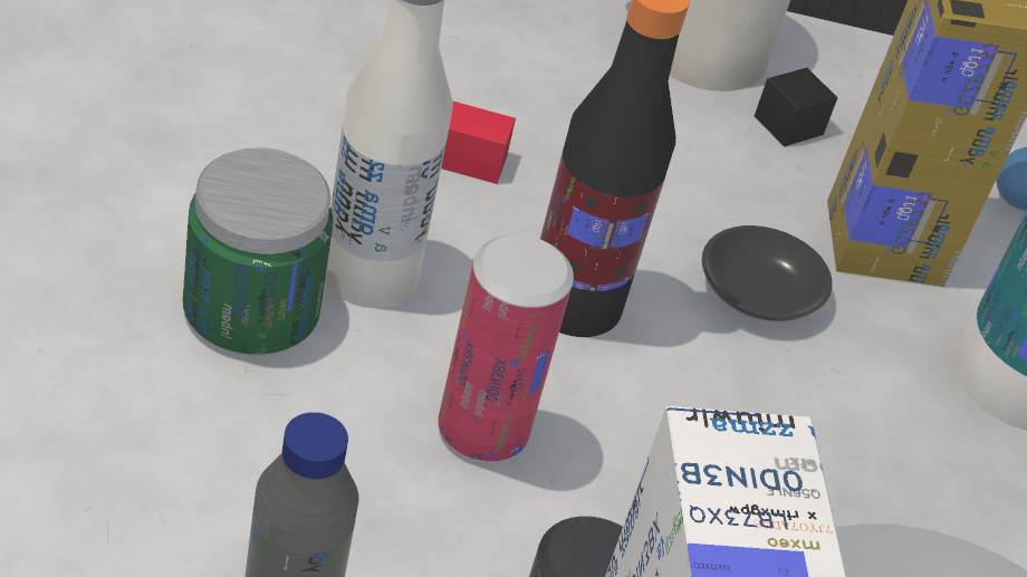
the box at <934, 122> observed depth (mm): 1109
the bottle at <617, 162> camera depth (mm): 1039
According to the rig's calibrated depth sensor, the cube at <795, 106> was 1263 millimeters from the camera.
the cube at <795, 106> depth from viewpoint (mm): 1263
